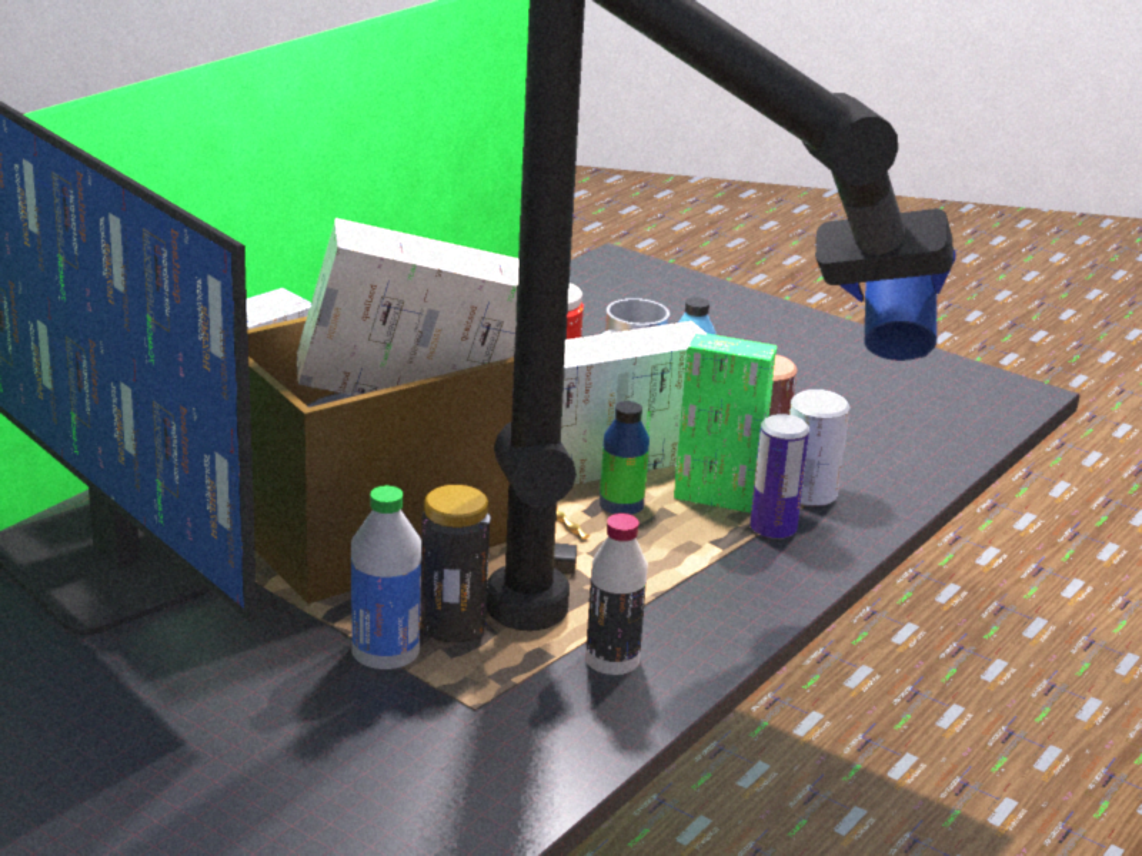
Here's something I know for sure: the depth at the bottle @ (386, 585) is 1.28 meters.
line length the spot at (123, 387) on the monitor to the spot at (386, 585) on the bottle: 0.23 meters
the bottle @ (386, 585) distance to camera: 1.28 meters
